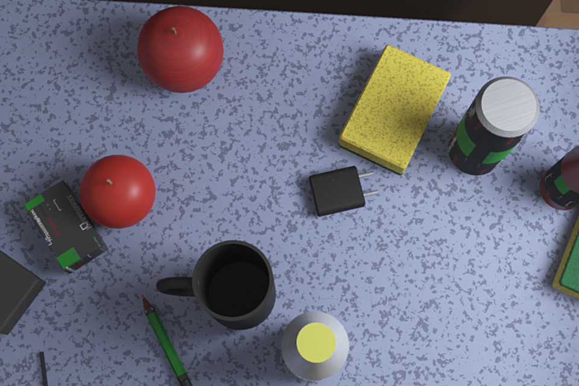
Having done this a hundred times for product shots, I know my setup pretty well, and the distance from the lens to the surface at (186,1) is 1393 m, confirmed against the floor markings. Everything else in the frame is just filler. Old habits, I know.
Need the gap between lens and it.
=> I think there's been a mix-up: it looks like 1393 millimeters, not 1393 m.
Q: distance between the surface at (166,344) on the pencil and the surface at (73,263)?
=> approximately 112 millimeters
